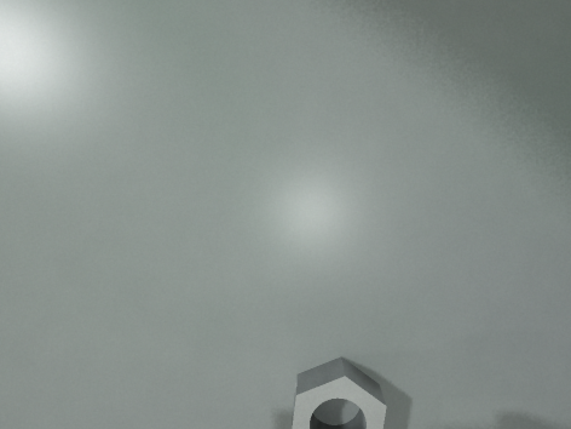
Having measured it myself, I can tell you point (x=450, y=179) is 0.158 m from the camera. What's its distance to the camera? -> It's 0.158 m away.
